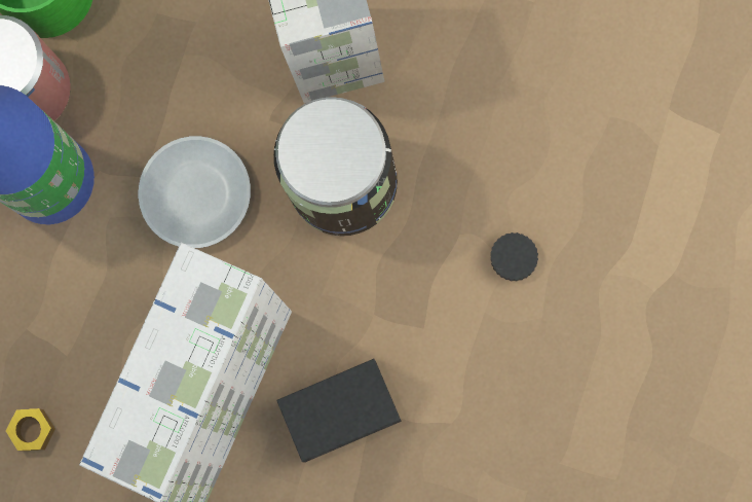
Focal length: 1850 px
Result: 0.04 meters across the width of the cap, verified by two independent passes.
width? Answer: 0.04 meters
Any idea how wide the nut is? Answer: 0.04 meters
